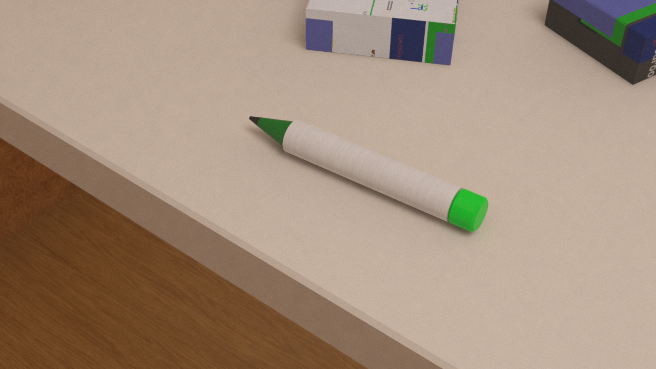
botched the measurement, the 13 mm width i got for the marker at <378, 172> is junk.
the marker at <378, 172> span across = 15 mm
